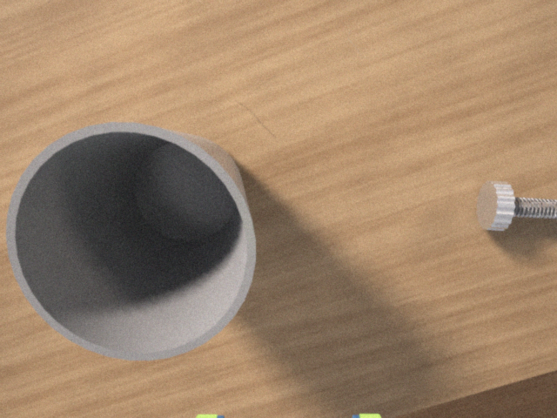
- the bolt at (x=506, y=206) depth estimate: 22.2 centimeters
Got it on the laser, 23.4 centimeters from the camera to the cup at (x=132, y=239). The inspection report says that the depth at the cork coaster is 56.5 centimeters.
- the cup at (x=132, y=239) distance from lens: 23.4 centimeters
